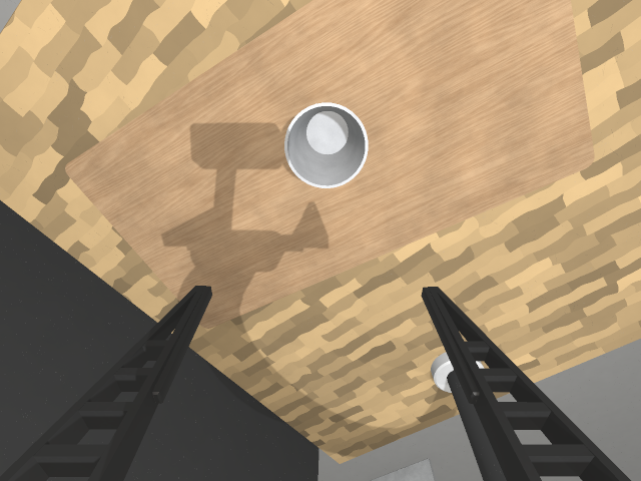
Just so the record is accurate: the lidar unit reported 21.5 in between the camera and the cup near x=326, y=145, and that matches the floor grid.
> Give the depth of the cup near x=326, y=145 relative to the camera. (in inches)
21.5 in.
